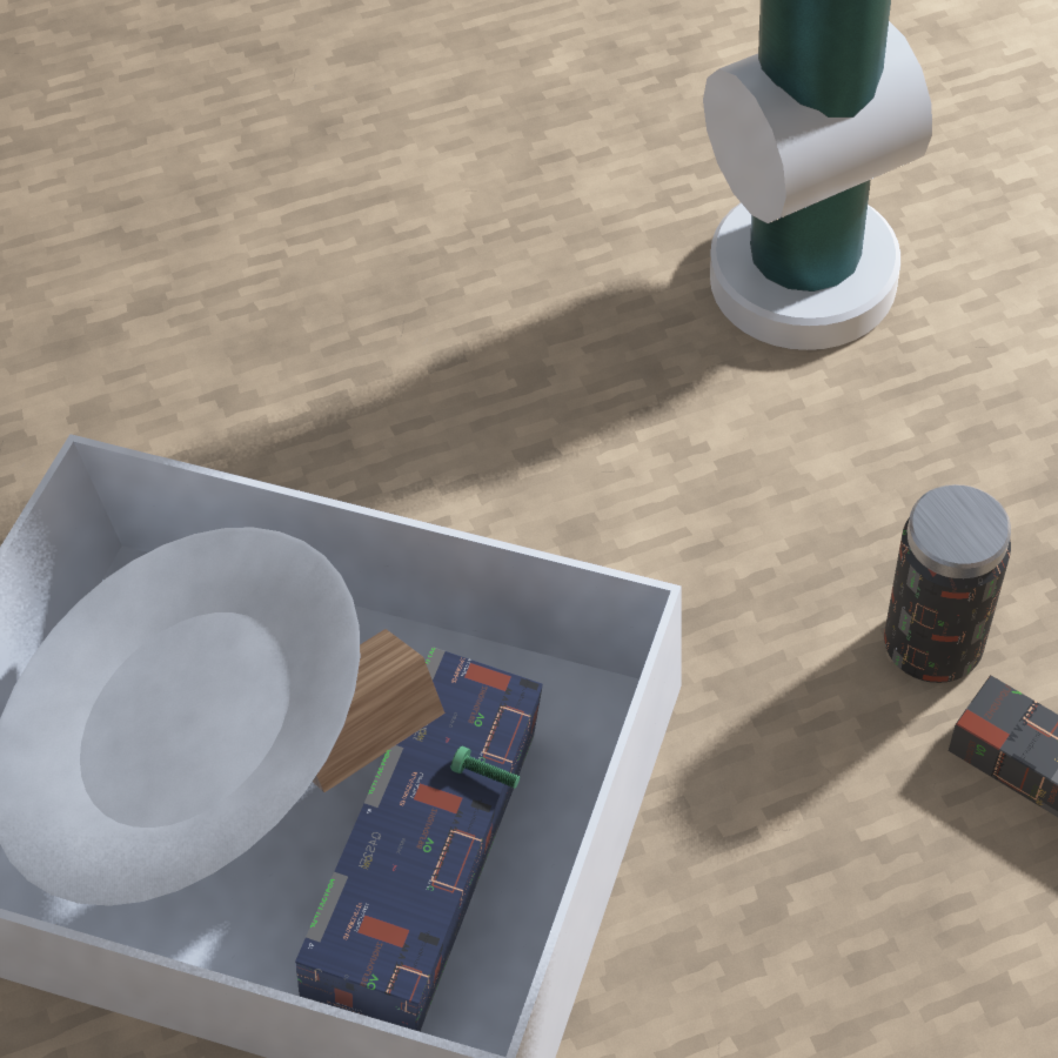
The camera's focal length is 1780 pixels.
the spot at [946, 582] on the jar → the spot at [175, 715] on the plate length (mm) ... 458
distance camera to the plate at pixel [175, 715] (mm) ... 1034
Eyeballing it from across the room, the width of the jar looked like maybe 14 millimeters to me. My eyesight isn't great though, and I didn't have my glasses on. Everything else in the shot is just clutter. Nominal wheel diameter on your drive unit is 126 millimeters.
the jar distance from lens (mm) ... 1062
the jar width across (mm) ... 64
